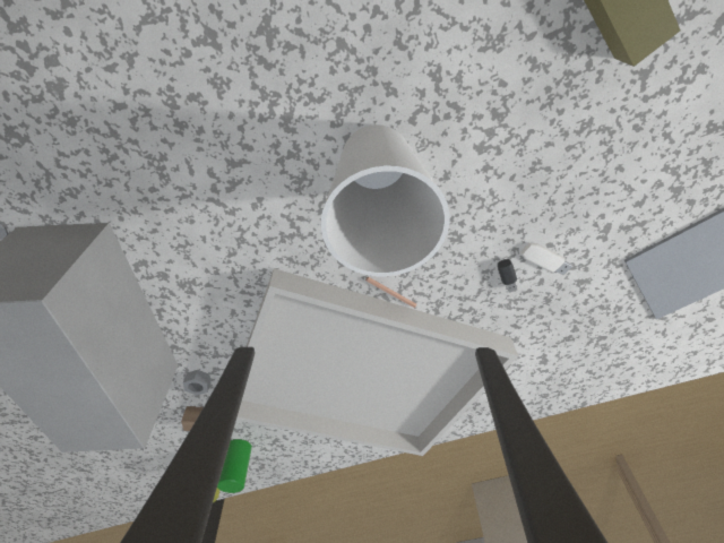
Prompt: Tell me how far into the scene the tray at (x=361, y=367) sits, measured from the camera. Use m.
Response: 0.47 m.

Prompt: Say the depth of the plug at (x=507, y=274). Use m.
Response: 0.38 m.

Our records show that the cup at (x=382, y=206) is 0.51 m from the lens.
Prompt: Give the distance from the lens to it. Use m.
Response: 0.51 m.

